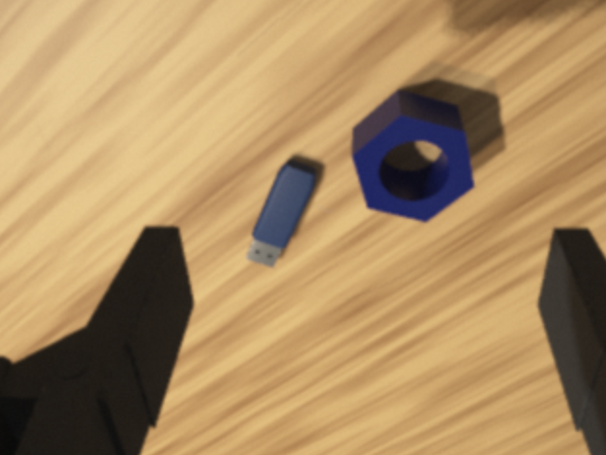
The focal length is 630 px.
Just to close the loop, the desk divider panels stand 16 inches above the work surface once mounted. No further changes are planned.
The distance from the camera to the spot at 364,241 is 10.1 inches.
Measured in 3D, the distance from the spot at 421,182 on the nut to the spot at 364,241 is 1.6 inches.
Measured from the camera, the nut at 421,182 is 8.9 inches away.
